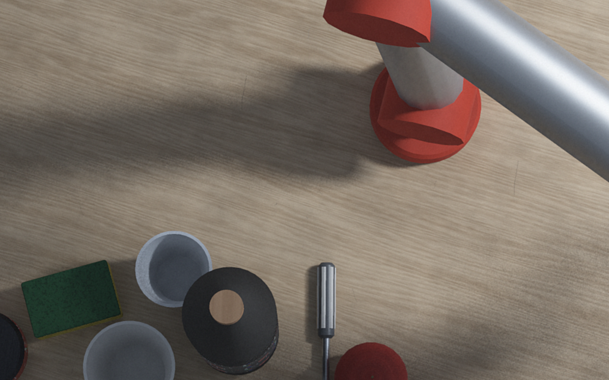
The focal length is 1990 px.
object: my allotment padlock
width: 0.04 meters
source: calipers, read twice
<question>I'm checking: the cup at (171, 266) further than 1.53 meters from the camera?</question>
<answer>Yep</answer>
